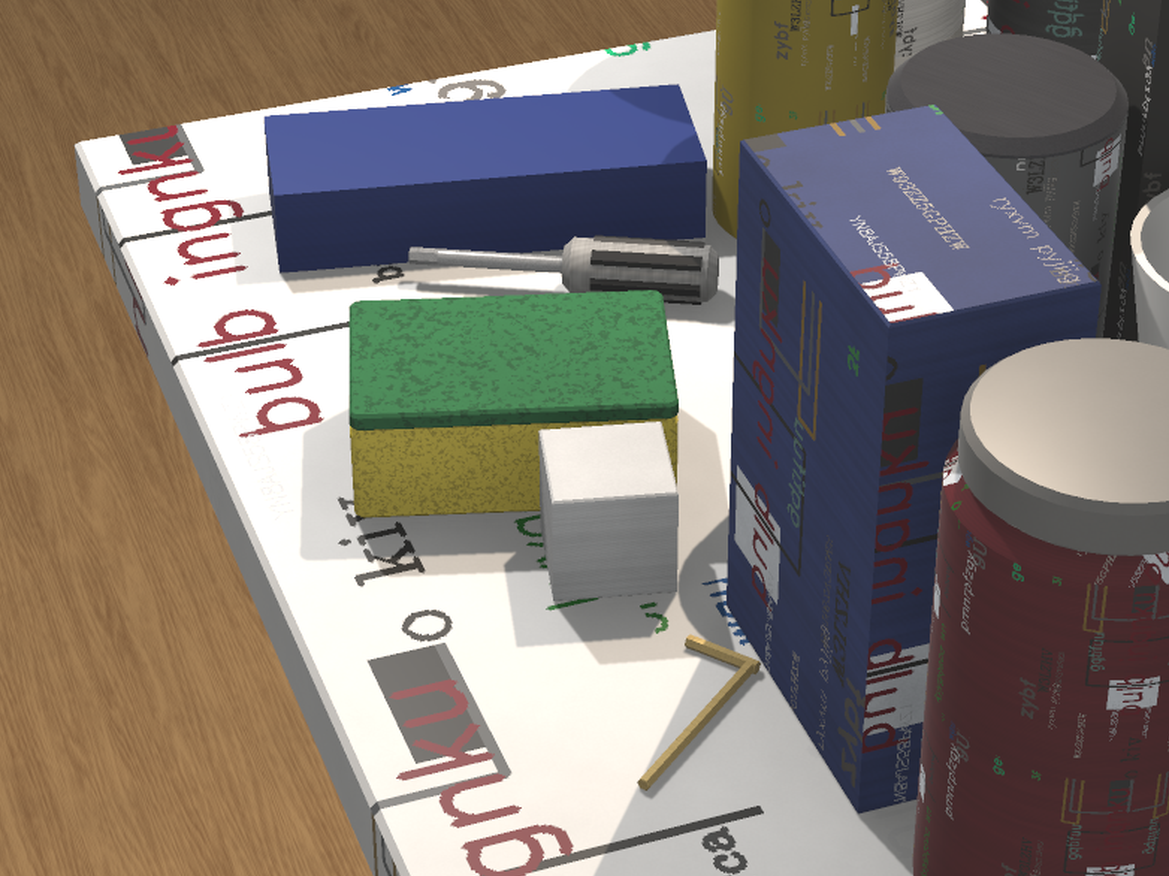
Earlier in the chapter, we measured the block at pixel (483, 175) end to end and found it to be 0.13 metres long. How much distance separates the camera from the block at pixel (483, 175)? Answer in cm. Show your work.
Physical span ≈ 13.0 cm (given)
Edges: (269, 194), (706, 161)
Span in pixels = √((706 − 269)² + (194 − 161)²) = 438 px
Focal length ≈ 3040 px
Distance from the camera = focal length × physical span / span in pixels = 3040 × 13.0 / 438 = 90.2 cm
